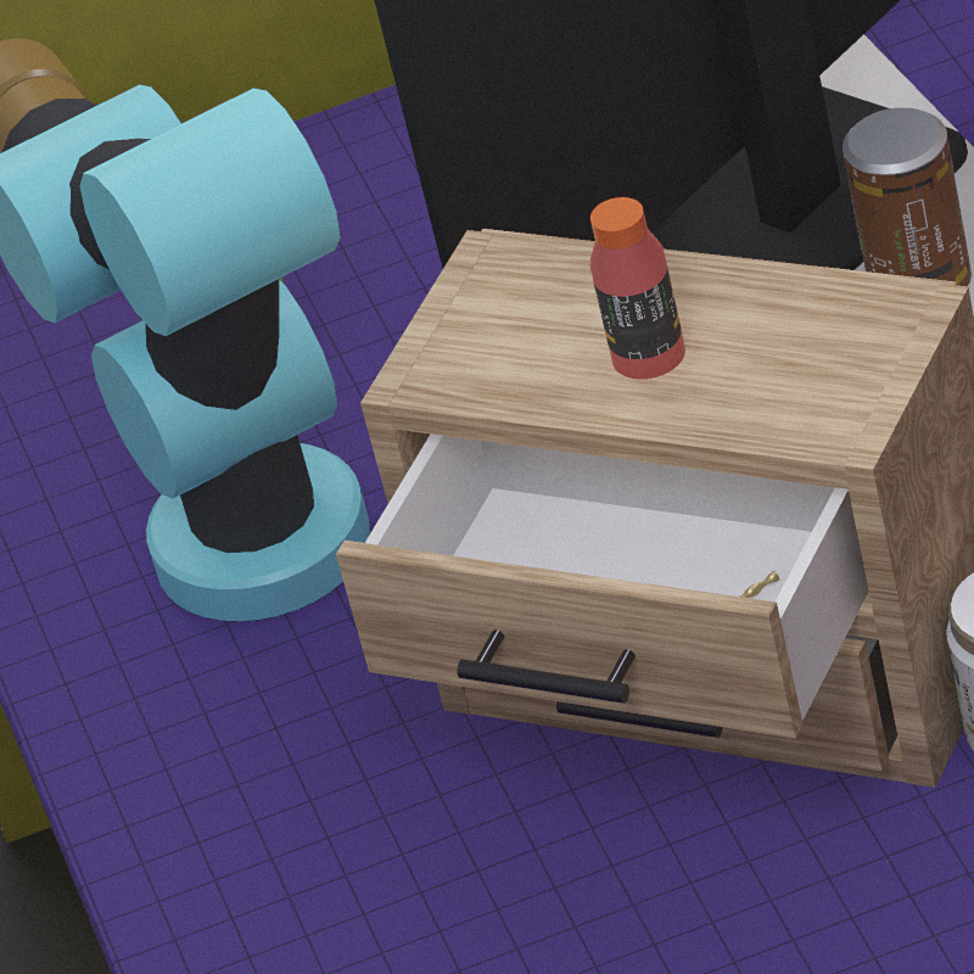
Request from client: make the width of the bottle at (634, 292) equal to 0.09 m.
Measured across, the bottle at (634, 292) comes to 0.04 m.
